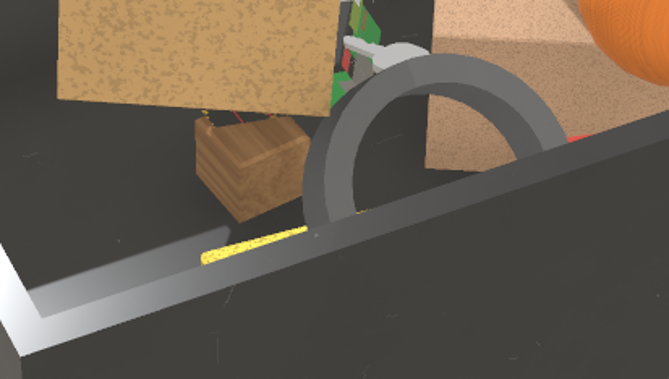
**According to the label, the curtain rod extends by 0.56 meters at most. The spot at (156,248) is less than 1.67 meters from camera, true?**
yes

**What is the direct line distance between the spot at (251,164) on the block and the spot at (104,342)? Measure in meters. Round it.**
roughly 0.25 meters

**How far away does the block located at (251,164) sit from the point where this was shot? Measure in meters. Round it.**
roughly 1.11 meters

